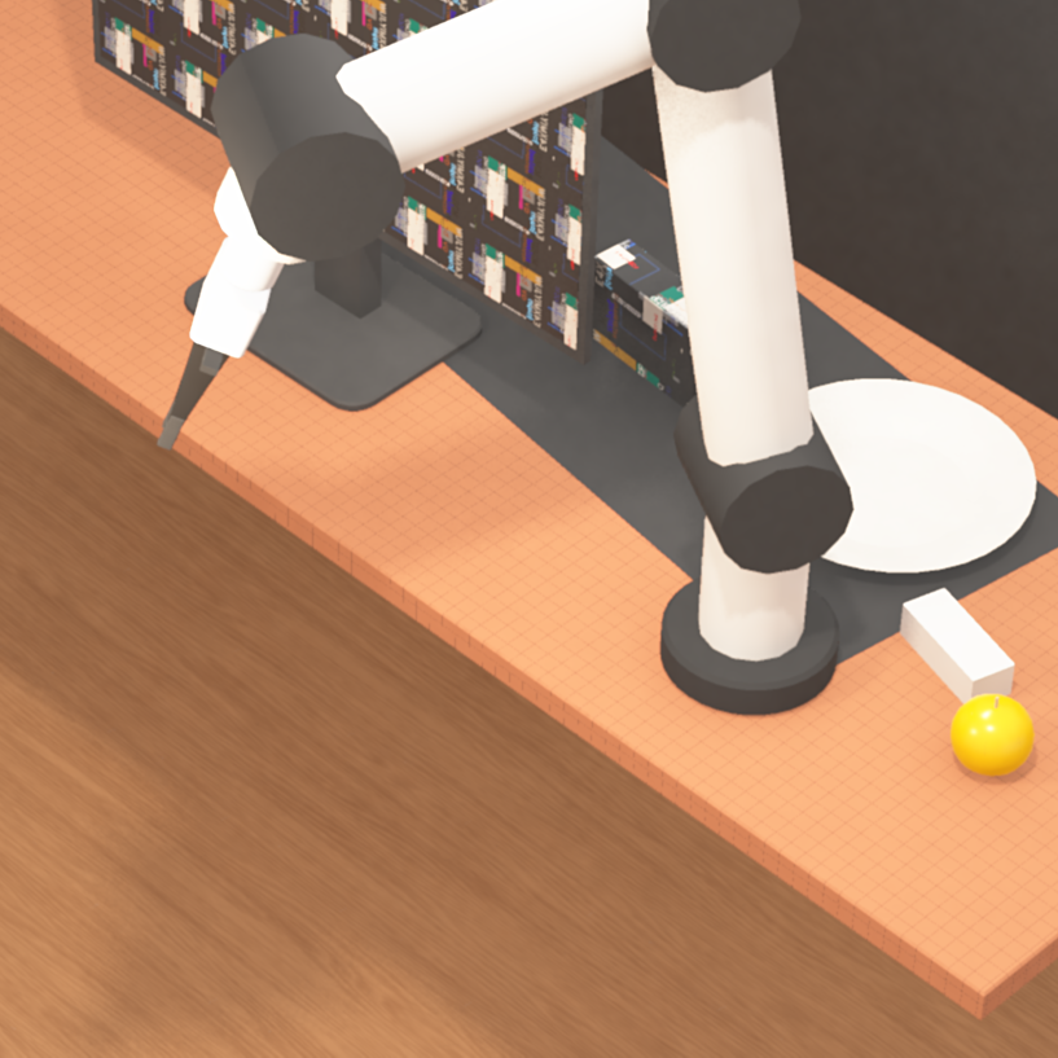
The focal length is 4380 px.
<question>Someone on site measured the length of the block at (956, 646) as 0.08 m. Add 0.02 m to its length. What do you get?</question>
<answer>That comes to 0.1 m.</answer>
